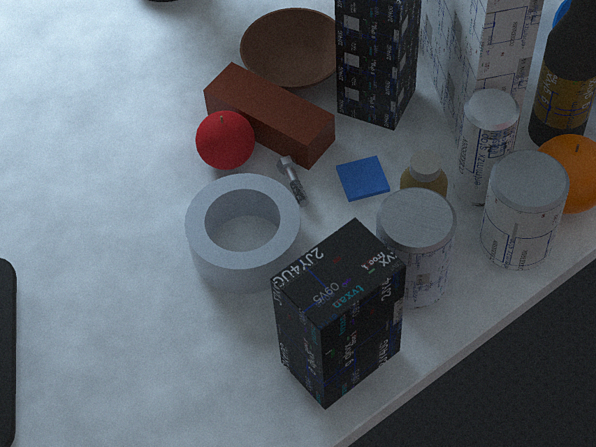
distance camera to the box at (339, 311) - 83.3 cm
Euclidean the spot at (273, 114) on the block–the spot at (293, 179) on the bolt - 7.4 cm
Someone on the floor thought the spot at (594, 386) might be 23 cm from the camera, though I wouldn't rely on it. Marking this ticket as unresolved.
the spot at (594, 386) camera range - 181.7 cm
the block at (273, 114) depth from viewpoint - 110.3 cm
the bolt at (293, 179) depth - 108.8 cm
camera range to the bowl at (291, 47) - 120.9 cm
